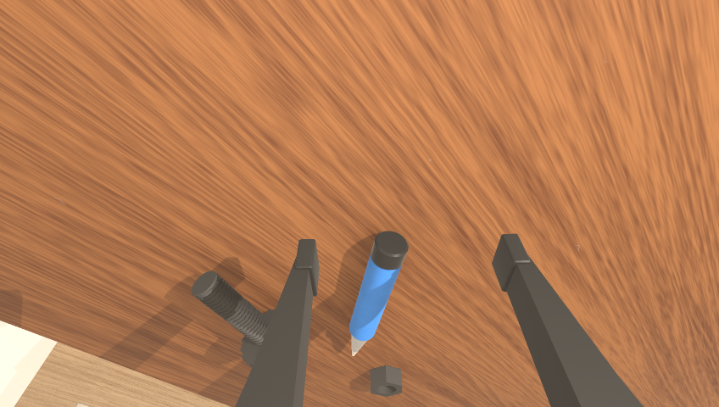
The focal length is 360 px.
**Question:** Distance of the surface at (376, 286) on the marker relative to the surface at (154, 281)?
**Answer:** About 13.8 cm.

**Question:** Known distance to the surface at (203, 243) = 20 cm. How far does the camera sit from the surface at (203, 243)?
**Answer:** 20 cm.

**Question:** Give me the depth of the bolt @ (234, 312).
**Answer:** About 20 cm.

